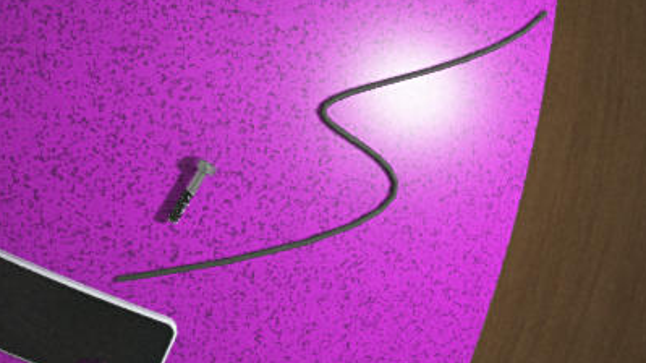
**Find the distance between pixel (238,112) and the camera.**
Depth: 12 inches.

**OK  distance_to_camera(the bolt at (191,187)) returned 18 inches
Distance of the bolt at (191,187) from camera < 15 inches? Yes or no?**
No.

